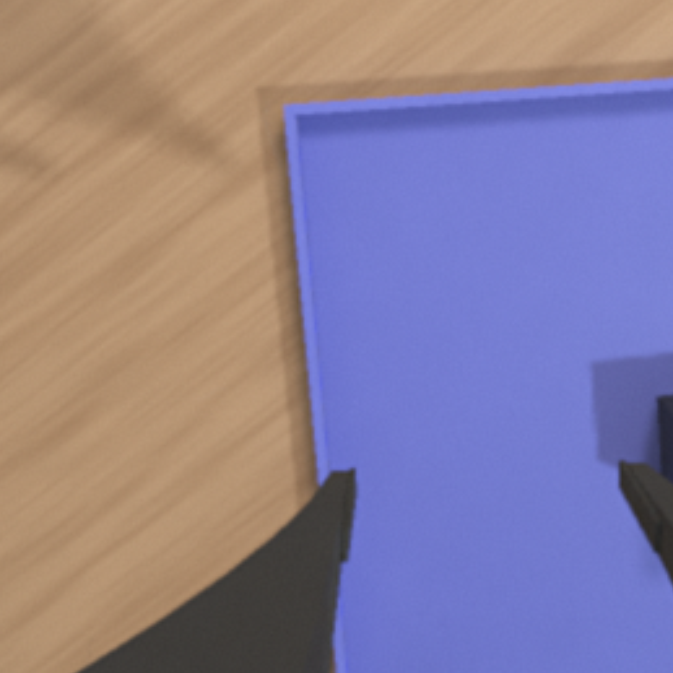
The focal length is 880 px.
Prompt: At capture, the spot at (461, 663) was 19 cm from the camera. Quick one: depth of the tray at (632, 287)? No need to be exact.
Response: 17 cm

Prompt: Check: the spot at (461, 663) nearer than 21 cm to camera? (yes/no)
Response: yes

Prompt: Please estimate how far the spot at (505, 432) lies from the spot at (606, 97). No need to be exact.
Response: 7 cm

